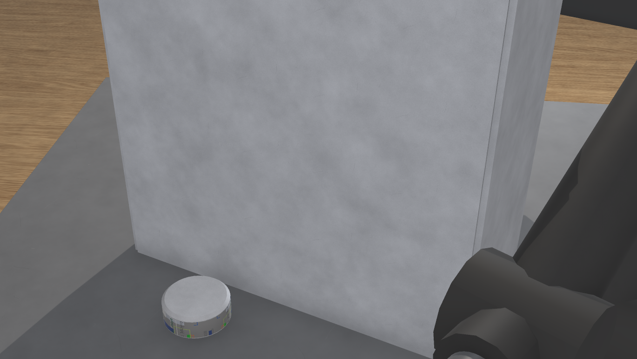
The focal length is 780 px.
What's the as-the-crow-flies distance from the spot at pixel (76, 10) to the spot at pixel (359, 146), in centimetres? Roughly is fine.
351 centimetres
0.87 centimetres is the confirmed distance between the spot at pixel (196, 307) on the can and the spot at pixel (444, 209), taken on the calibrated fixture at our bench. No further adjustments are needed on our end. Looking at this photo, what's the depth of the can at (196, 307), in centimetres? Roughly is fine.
95 centimetres
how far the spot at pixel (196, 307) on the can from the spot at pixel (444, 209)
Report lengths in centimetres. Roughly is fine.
That 0.87 centimetres doesn't fit this picture. I'd estimate 33 centimetres.
